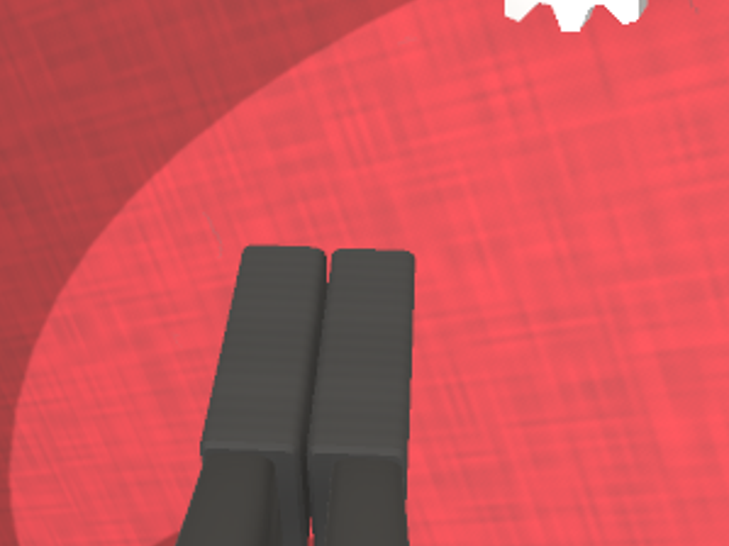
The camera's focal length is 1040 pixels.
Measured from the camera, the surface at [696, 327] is 8.8 inches away.
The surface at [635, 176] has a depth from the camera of 8.4 inches.
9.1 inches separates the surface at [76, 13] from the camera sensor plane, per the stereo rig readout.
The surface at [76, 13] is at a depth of 9.1 inches.
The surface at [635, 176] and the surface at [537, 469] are 3 inches apart.
